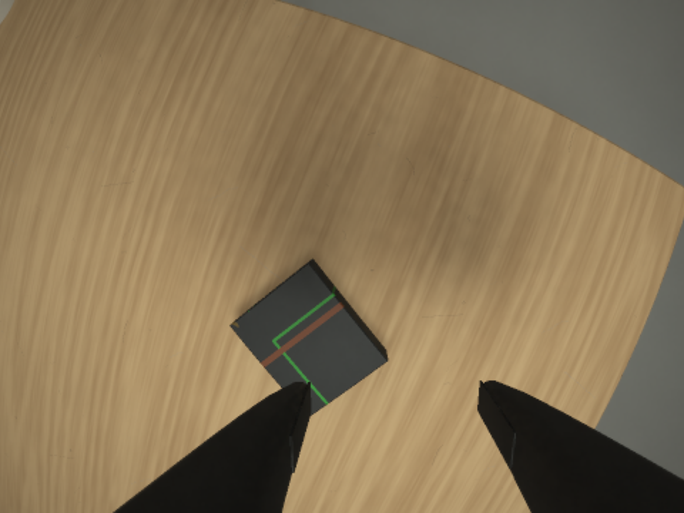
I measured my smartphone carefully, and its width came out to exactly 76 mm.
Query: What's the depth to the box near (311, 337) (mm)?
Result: The box near (311, 337) has a depth from the camera of 272 mm.
